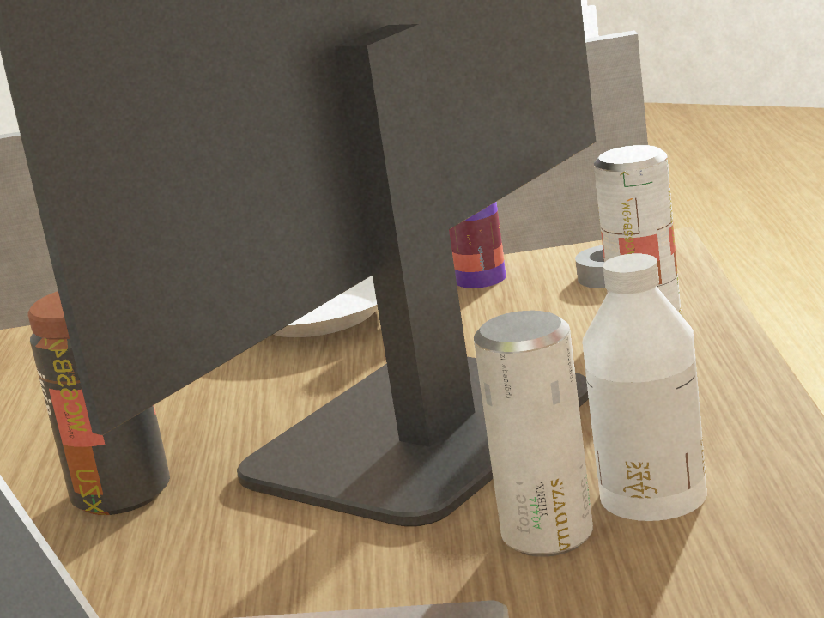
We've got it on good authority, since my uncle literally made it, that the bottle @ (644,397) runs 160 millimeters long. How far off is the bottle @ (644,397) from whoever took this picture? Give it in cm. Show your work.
Actual span = 16.0 cm (given)
Edge pixels: (629, 254), (654, 520)
Span in the image = √((654 - 629)² + (520 - 254)²) = 267 px
Focal length ≈ 1480 px
Depth = focal length · actual span / span in the image = 1480 · 16.0 / 267 = 88.7 cm
